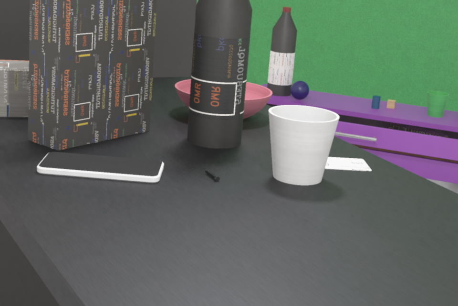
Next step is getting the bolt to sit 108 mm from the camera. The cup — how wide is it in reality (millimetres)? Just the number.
72

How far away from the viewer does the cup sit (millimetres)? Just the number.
1030

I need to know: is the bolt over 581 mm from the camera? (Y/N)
Y

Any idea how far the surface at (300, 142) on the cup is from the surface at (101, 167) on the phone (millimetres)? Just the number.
239

